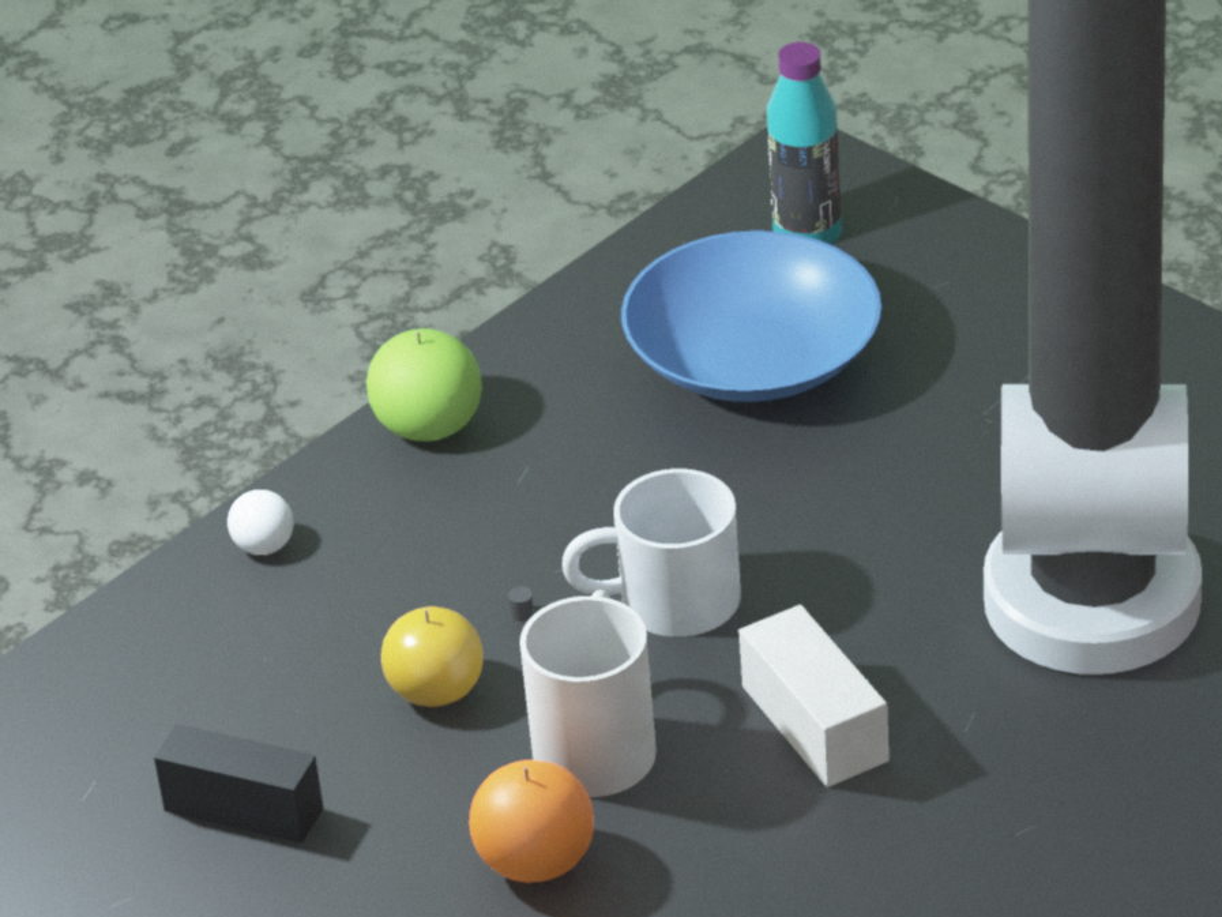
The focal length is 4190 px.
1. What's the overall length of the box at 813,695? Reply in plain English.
It's about 0.4 feet long.
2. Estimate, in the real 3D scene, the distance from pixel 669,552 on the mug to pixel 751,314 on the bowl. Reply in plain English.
I get 1.1 feet.
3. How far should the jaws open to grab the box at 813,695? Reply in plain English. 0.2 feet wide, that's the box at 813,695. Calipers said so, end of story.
0.2 feet
